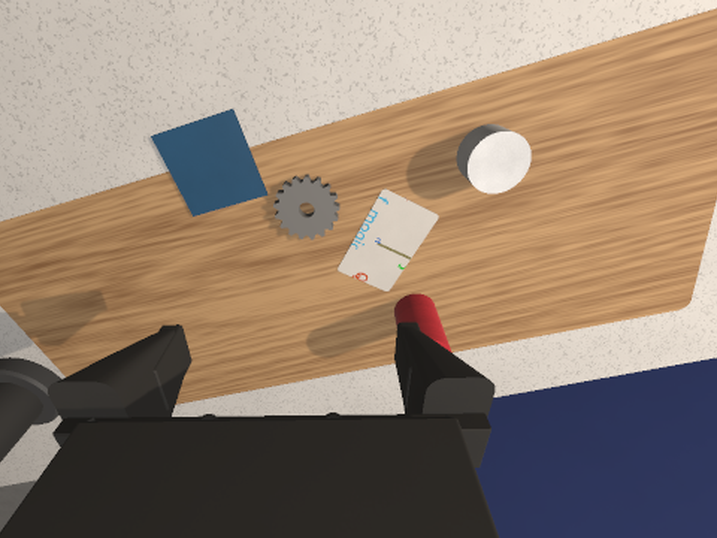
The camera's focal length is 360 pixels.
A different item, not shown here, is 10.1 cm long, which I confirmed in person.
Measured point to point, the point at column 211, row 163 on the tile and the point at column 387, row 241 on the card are 15.6 cm apart.
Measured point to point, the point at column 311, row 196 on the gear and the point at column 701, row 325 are 40.1 cm apart.
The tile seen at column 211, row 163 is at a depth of 27.5 cm.
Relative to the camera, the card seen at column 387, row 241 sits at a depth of 31.7 cm.
